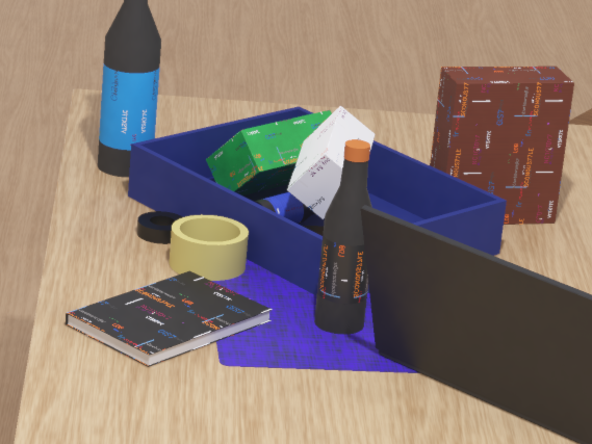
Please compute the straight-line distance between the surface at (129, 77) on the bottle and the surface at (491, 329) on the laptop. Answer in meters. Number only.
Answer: 0.78
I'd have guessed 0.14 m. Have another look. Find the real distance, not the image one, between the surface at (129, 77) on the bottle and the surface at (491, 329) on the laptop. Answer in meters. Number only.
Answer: 0.78
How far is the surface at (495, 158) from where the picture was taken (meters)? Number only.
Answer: 3.18
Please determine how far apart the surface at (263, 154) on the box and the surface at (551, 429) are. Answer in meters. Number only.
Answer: 0.67
